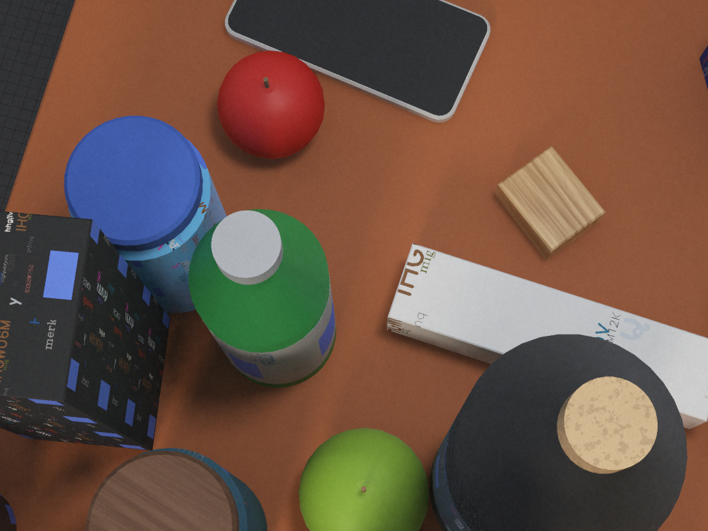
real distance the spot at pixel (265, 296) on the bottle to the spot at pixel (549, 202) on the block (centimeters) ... 22.7
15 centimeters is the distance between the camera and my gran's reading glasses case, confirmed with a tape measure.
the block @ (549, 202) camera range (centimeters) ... 71.6
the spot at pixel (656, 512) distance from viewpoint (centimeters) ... 45.6
